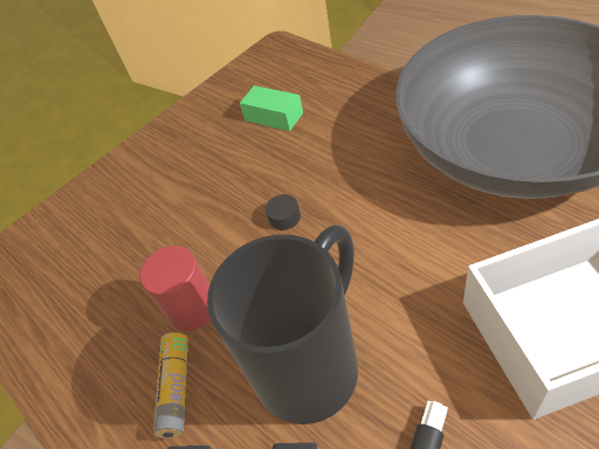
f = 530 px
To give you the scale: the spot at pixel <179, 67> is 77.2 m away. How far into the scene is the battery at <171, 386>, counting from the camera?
13.3 in
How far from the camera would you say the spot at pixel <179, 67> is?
Roughly 77.2 in. The 77.2 m figure must have the wrong number or unit.
